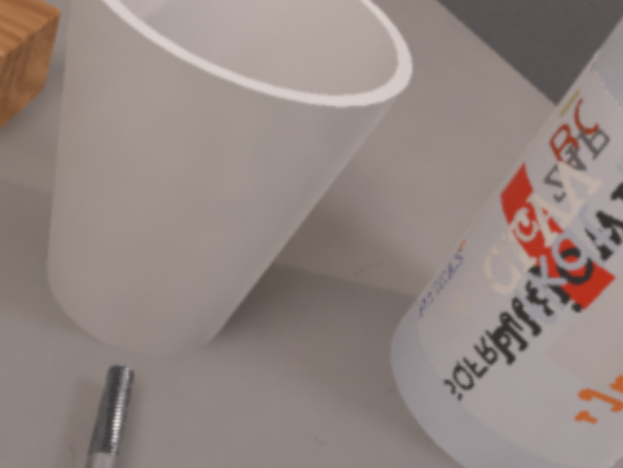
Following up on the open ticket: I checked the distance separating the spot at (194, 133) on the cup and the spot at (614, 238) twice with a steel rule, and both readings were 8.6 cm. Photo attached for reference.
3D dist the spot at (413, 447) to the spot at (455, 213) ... 11.4 cm.
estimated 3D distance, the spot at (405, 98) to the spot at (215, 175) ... 21.5 cm.
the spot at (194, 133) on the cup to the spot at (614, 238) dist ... 8.6 cm.
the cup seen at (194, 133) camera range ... 14.2 cm.
